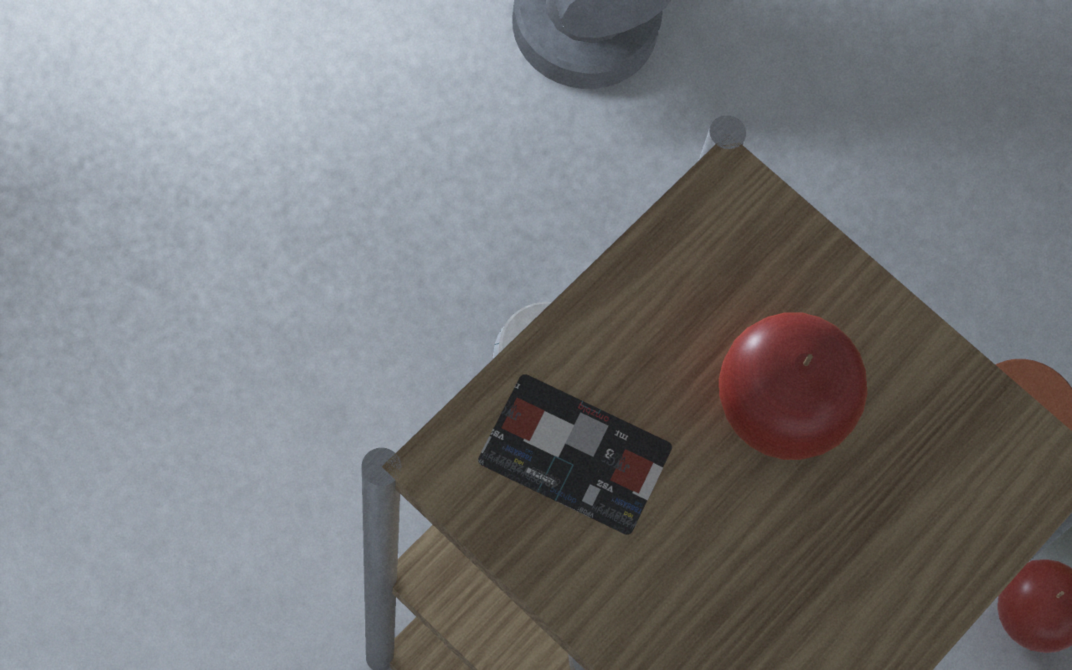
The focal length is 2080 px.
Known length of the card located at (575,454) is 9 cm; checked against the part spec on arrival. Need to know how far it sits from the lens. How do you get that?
Physical span ≈ 9.0 cm (from the question)
Edges: (499, 417), (651, 490)
Apparent span = √((651 - 499)² + (490 - 417)²) = 169 px
Distance from the camera = focal length × physical span / apparent span = 2080 × 9.0 / 169 = 110.8 cm
